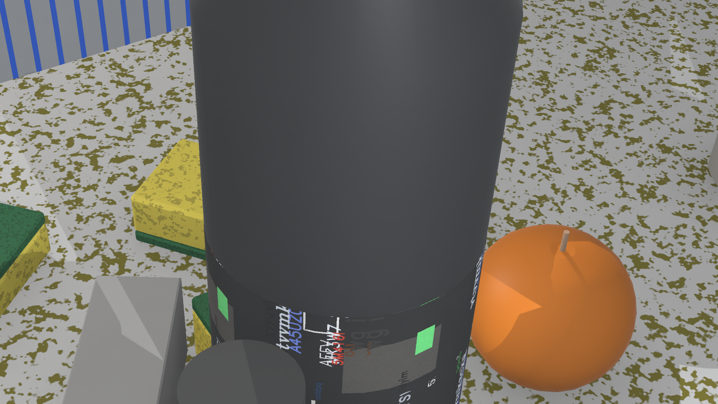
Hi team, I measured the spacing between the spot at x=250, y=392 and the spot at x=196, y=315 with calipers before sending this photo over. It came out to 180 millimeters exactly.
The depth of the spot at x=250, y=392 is 196 millimeters.
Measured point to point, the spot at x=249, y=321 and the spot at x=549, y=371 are 143 millimeters apart.
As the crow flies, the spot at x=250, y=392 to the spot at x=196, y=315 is 180 millimeters.
